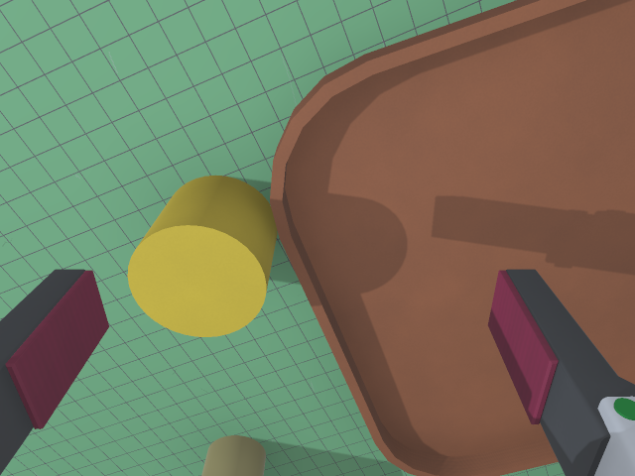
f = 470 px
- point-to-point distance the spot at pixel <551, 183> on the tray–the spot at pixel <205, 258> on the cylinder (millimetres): 153
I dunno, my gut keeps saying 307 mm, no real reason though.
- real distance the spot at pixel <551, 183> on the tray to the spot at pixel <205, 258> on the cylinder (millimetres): 153
